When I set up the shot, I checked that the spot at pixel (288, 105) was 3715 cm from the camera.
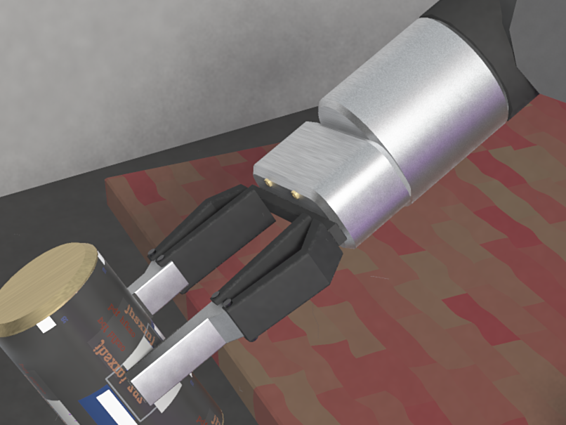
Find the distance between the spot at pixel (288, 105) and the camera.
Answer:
It looks closer to 3715 millimeters, so I'd double-check that 3715 cm.
